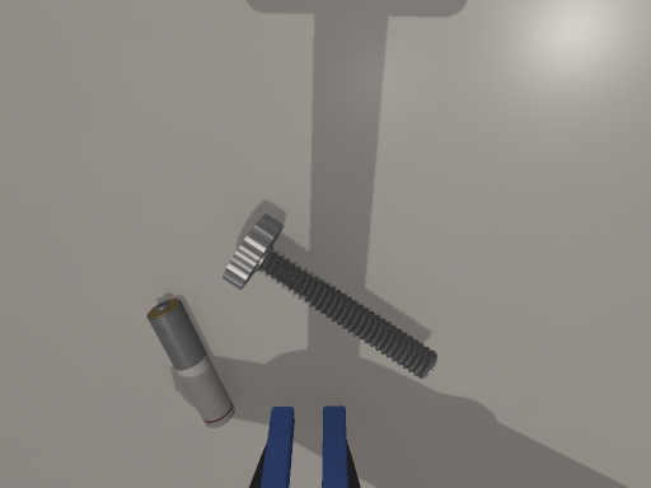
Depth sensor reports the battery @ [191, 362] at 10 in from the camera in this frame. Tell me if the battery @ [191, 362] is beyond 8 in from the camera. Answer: yes
